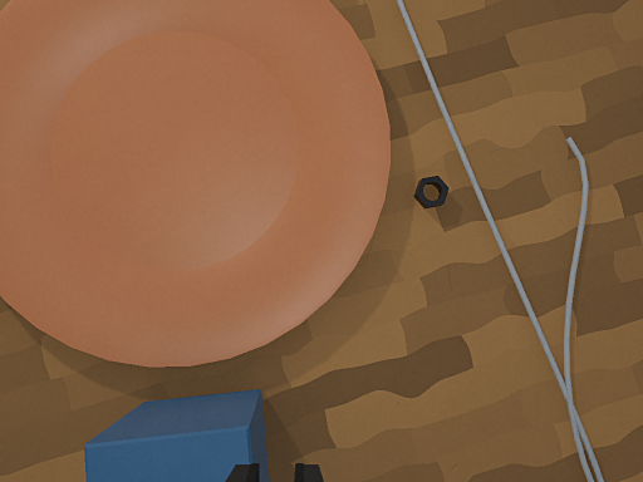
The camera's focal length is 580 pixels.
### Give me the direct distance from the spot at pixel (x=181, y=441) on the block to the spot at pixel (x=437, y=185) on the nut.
19 cm.

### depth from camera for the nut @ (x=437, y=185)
32.5 cm.

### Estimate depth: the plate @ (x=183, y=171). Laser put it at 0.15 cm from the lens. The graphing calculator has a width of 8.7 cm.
I think there's been a mix-up: it looks like 32 cm, not 0.15 cm.

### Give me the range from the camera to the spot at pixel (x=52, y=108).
31.8 cm.

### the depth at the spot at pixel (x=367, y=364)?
31.9 cm.

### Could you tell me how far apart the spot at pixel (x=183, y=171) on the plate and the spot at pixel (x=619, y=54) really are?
26.2 cm.

